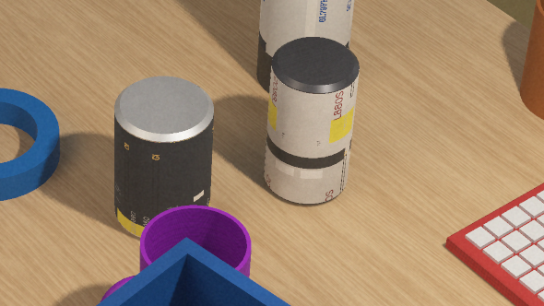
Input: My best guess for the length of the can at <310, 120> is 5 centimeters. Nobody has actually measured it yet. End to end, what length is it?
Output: Around 13 centimeters
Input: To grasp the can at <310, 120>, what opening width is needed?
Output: Around 6 centimeters
